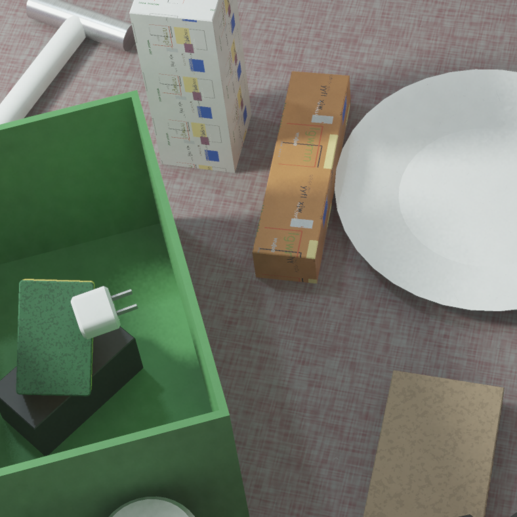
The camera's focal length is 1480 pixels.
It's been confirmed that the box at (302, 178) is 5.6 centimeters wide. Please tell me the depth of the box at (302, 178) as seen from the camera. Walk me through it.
Real size = 5.6 cm (as stated)
Edge pixels: (270, 170), (334, 182)
Size in the image = √((334 - 270)² + (182 - 170)²) = 65 px
Distance from the camera = focal length × real size / size in the image = 1480 × 5.6 / 65 = 127.5 cm
